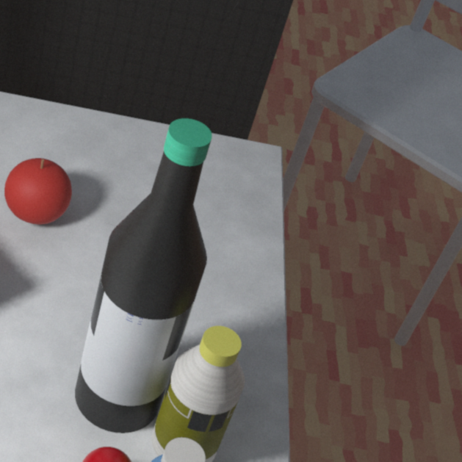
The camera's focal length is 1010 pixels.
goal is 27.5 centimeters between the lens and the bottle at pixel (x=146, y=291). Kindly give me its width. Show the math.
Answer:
Distance ≈ 75.7 cm
Edge pixels: (104, 260), (197, 290)
Size in pixels = √((197 − 104)² + (290 − 260)²) = 98 px
Physical size = distance × size in pixels / focal length = 75.7 × 98 / 1010 = 7.3 cm
